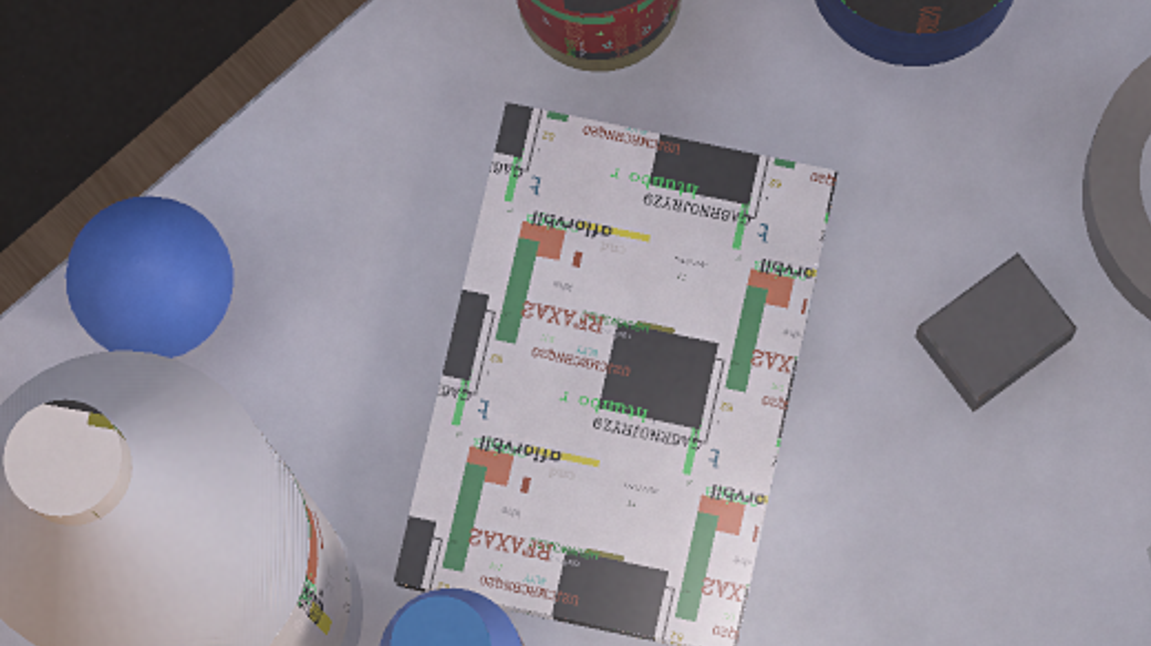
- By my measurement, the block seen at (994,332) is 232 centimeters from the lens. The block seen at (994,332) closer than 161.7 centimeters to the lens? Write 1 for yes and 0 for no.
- 0
